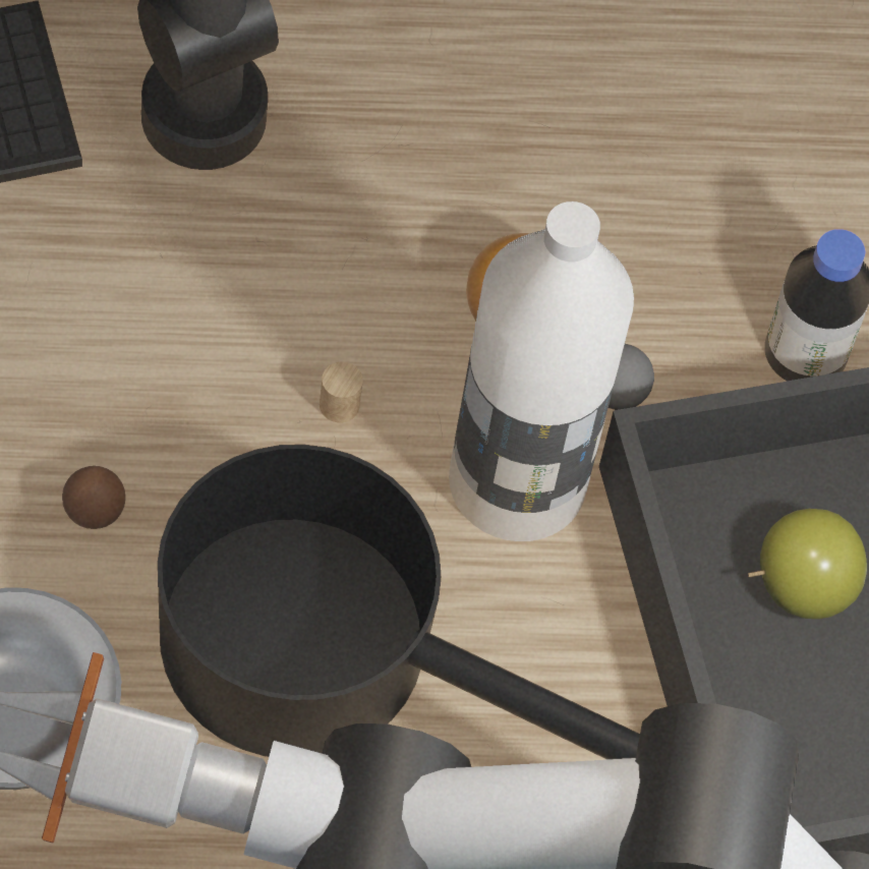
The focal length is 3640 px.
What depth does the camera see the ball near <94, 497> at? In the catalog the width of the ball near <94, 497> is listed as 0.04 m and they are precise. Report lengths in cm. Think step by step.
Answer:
Physical span ~ 4.0 cm (your figure)
Edge pixels: (62, 497), (124, 497)
Span in pixels = 124 - 62 = 62 px
Depth = focal length * physical span / span in pixels = 3640 * 4.0 / 62 = 234.8 cm
